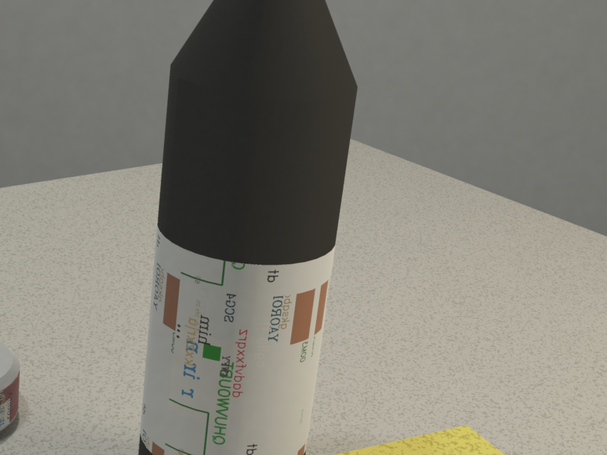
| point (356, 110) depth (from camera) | 122 in. |
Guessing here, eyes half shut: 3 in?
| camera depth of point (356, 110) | 122 in. |
